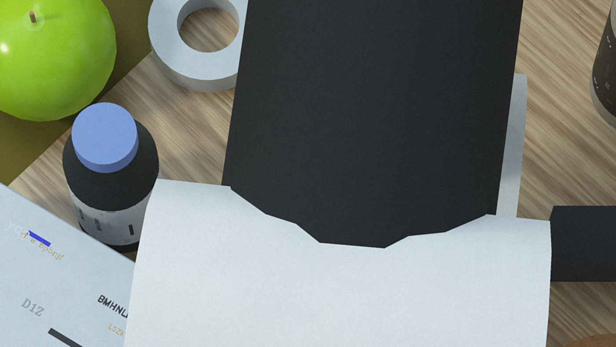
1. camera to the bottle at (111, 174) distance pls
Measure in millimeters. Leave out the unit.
1213
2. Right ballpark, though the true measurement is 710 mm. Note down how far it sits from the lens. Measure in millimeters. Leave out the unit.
710
